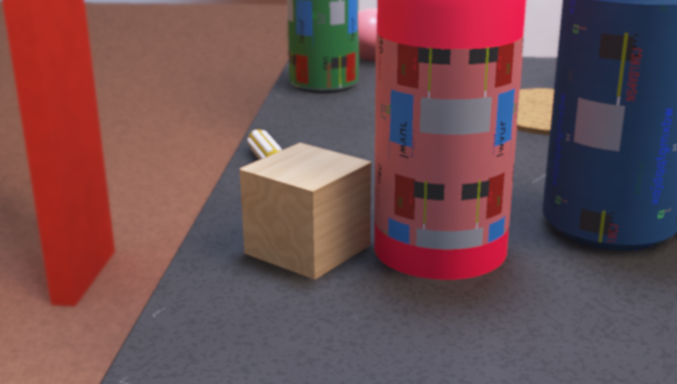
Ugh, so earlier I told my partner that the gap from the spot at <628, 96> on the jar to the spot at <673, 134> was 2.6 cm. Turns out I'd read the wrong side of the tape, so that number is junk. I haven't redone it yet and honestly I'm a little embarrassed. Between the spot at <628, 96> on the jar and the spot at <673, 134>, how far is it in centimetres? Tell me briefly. Estimated: 2.9 cm.
